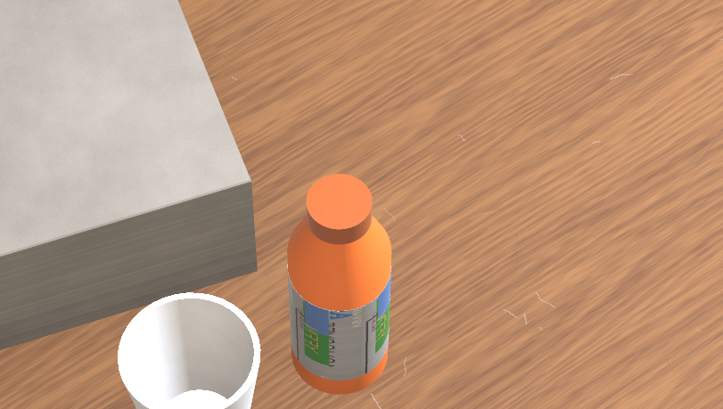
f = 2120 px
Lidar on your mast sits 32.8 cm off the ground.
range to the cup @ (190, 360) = 103.9 cm.
